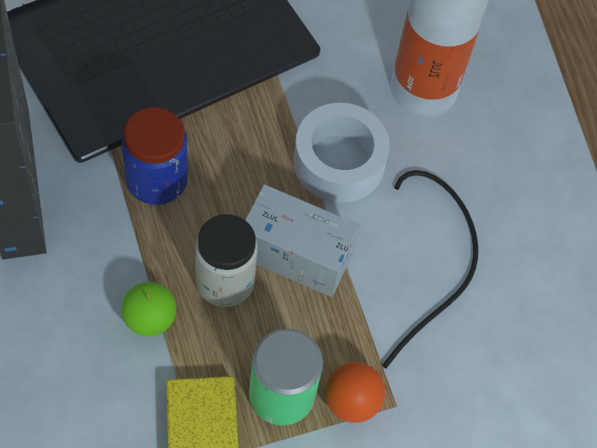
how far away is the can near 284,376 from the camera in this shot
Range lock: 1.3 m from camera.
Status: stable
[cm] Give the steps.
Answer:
Depth ~ 130.0 cm (as stated)
No estimate is needed, so the answer is 130.0 cm.
